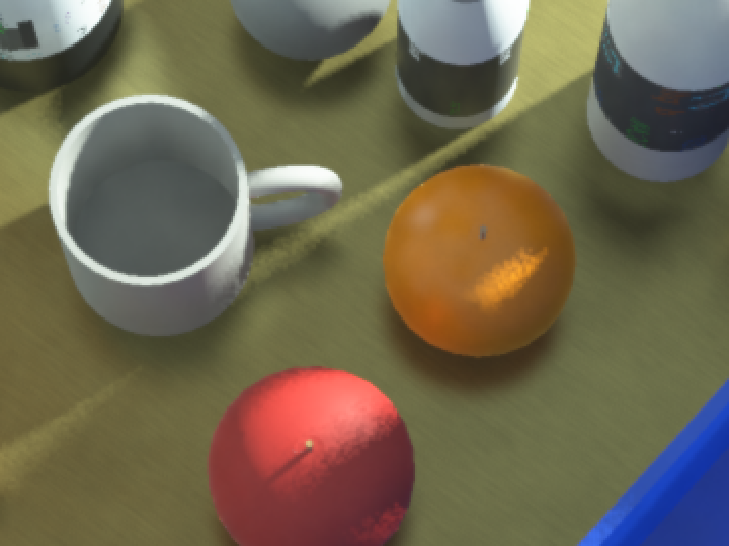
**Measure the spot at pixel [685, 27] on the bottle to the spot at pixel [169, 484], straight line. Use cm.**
Approximately 28.3 cm.

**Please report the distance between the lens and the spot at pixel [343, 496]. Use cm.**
Approximately 120.2 cm.

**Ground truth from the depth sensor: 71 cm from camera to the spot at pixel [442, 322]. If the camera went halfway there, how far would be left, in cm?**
35.5 cm.

